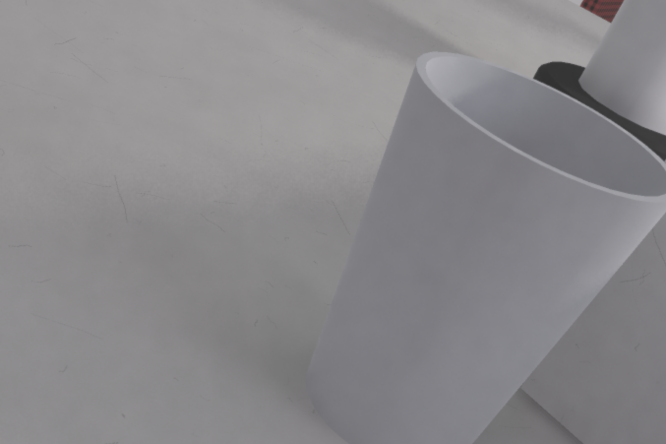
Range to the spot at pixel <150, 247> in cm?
37.8 centimetres
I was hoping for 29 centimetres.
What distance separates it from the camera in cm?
37.8 centimetres
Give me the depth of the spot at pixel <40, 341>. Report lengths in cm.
30.6 centimetres
